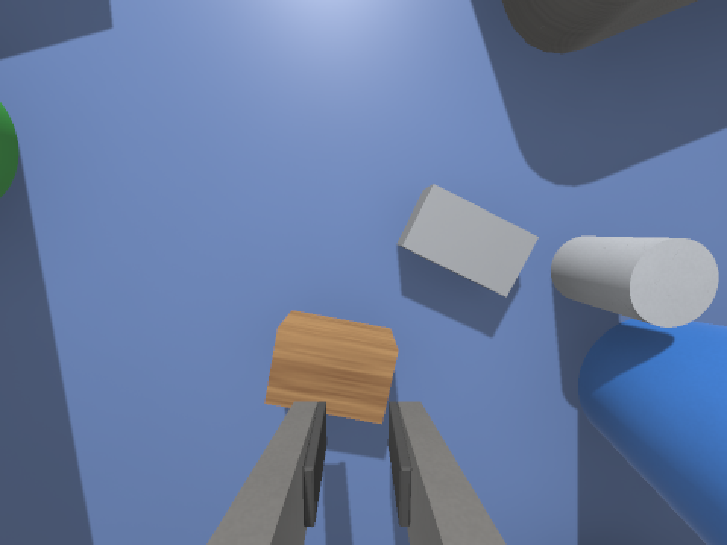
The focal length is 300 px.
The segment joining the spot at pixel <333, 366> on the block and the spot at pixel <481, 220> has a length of 7 cm.
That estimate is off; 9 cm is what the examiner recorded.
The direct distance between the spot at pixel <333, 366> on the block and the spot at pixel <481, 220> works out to 9 cm.
